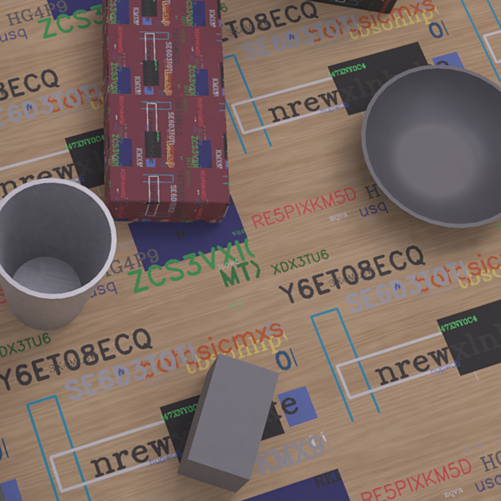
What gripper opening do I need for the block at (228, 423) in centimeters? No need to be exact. 5
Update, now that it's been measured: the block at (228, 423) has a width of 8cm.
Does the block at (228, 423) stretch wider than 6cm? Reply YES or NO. YES
